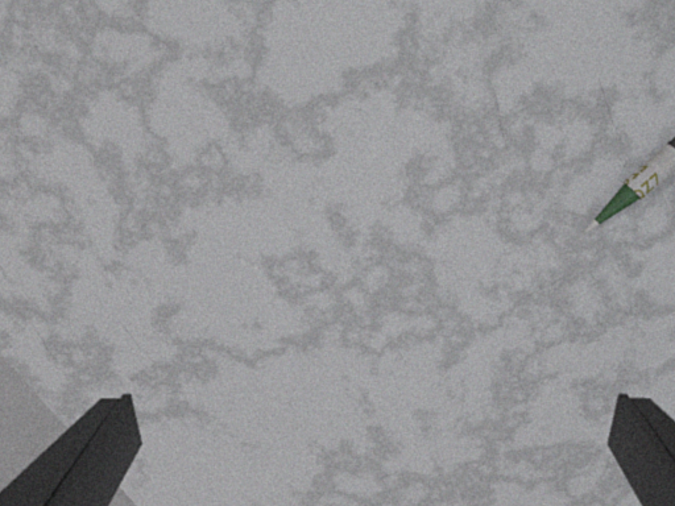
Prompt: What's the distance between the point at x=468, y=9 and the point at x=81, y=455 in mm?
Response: about 183 millimetres

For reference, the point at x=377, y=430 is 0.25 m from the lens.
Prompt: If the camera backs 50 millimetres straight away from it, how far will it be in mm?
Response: 300 millimetres

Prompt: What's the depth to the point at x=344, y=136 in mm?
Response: about 202 millimetres

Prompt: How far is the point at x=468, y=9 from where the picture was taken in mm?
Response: about 184 millimetres

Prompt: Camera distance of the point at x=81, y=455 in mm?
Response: about 69 millimetres

